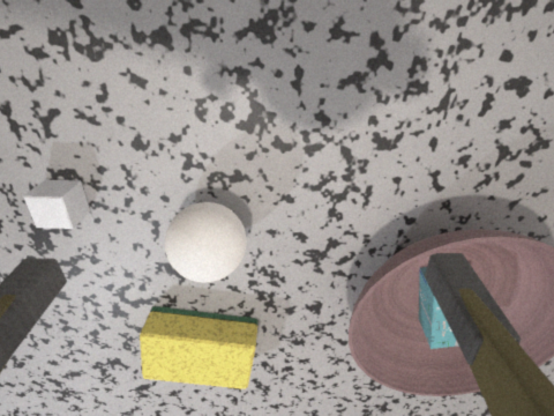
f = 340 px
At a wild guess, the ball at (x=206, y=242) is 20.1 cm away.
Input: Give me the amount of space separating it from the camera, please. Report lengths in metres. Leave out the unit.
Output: 0.221
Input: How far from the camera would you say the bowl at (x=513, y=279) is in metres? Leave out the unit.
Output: 0.281
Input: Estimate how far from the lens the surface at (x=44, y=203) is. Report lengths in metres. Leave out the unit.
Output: 0.24
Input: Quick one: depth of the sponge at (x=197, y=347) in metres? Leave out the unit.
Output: 0.303
